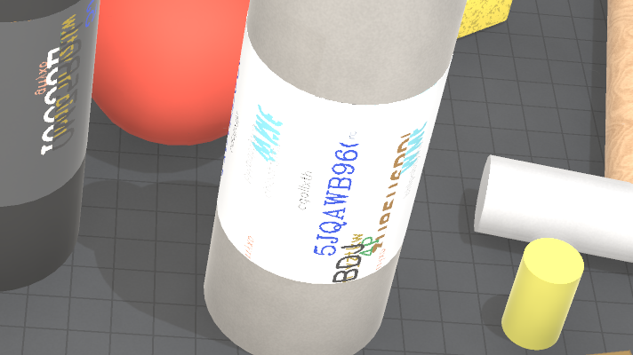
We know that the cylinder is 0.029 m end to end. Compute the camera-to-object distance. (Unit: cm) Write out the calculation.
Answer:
Real span = 2.9 cm (from the question)
Edges: (525, 347), (560, 241)
Apparent span = √((560 - 525)² + (347 - 241)²) = 112 px
Focal length ≈ 1870 px
Distance from the camera = focal length · real span / apparent span = 1870 · 2.9 / 112 = 48.4 cm
